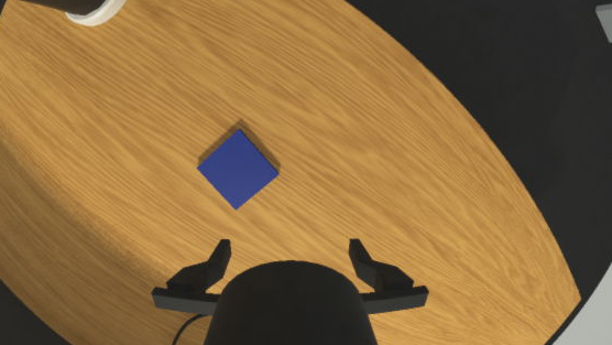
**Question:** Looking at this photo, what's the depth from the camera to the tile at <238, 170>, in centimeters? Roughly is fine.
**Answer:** Roughly 24 cm from the viewpoint.

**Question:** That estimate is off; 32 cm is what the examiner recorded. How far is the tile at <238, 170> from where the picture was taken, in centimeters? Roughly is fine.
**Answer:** I'll go with the given 32 cm.

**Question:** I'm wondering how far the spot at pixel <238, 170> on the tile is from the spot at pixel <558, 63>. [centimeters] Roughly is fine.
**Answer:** It comes to 255 cm.

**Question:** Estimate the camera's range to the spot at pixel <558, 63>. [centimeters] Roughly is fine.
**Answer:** 138 cm from the camera.

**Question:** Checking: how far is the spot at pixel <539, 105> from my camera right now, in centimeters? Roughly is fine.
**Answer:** The camera is 146 cm from the spot at pixel <539, 105>.

